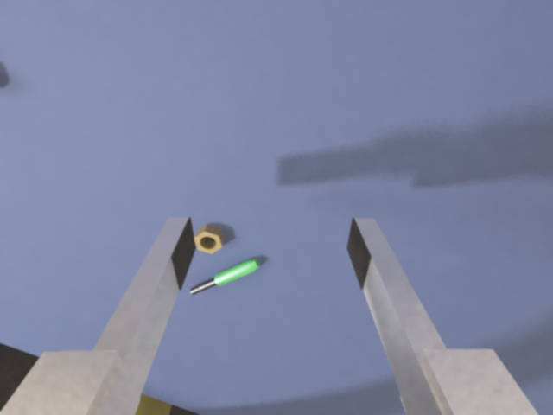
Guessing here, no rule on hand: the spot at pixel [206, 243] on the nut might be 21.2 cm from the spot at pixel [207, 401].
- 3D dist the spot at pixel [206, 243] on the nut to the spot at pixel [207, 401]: 28.5 cm
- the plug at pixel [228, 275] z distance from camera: 23.3 cm
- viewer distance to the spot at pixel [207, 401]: 37.9 cm
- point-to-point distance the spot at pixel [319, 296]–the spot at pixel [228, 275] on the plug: 8.9 cm
